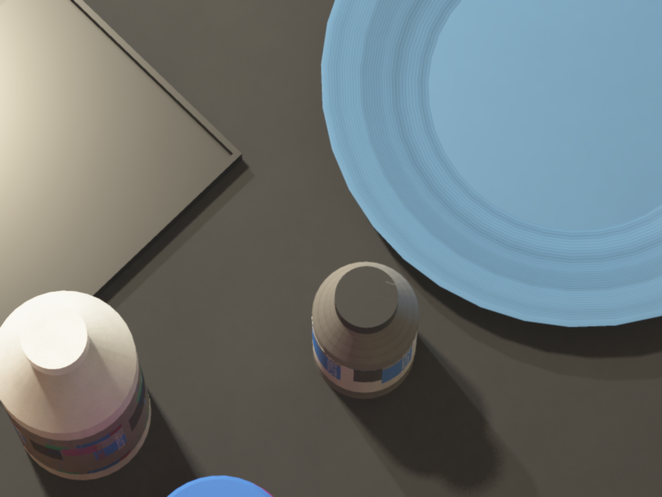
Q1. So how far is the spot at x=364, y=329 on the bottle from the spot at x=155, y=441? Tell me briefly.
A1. Straight line: 0.15 m.

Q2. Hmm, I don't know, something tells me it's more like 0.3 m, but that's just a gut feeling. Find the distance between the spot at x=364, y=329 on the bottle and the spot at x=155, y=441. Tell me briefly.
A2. Close to 0.15 m.

